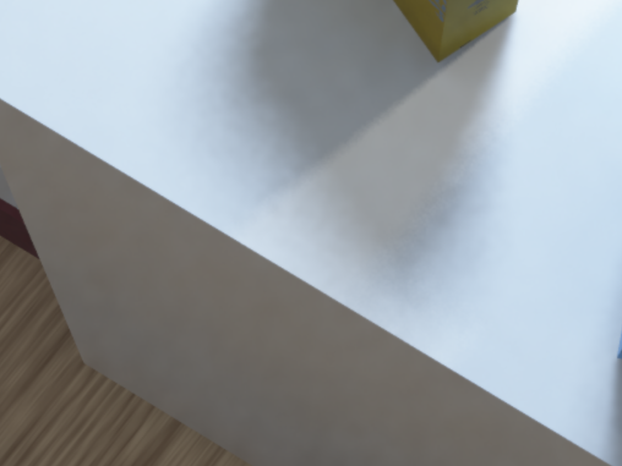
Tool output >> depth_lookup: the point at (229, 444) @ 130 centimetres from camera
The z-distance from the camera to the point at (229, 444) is 130 centimetres.
